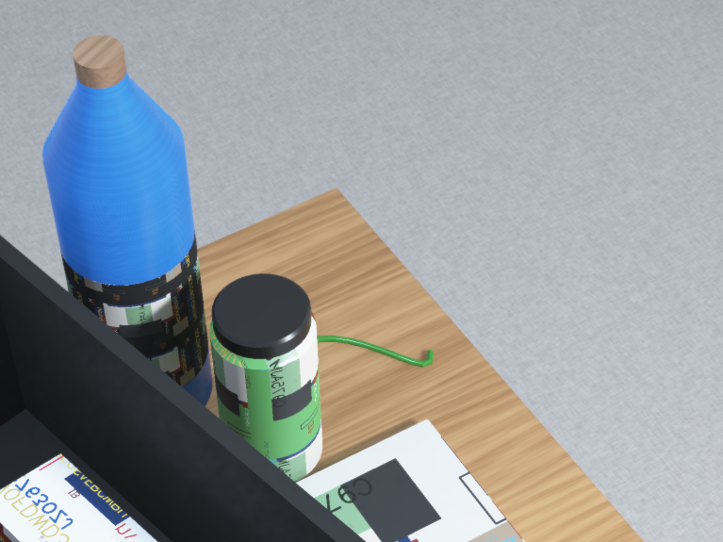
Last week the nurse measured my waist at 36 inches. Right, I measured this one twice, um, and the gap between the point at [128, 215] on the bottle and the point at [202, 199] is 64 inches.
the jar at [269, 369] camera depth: 45 inches
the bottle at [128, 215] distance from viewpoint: 44 inches
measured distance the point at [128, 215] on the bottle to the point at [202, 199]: 64 inches
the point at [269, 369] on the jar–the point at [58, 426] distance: 7 inches
